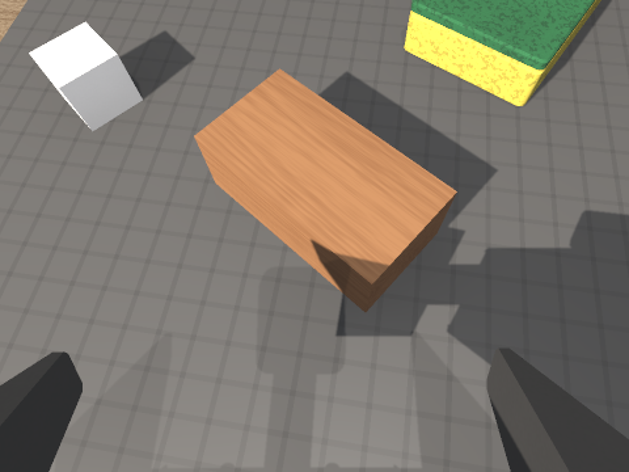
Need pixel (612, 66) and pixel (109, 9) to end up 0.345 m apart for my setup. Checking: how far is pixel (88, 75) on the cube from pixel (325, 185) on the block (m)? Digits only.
0.131
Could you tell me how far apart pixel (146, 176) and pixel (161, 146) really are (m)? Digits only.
0.019
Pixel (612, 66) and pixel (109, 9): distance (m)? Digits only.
0.296
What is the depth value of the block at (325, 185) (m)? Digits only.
0.17
